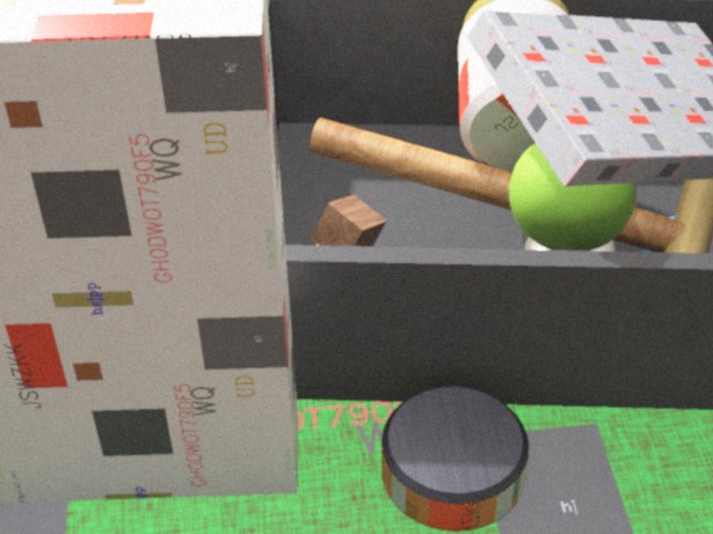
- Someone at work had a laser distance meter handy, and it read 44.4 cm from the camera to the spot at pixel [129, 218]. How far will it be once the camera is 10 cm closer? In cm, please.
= 34.4
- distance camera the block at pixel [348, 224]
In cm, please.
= 59.4
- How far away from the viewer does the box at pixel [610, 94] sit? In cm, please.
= 57.3
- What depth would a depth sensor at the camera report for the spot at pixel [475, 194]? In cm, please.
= 64.1
